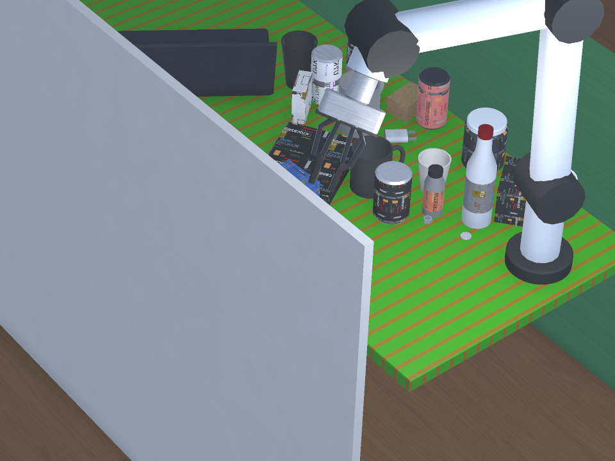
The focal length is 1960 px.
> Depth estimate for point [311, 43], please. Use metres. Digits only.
4.24
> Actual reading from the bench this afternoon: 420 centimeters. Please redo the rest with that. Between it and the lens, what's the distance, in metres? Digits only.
4.2
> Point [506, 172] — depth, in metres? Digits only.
3.9
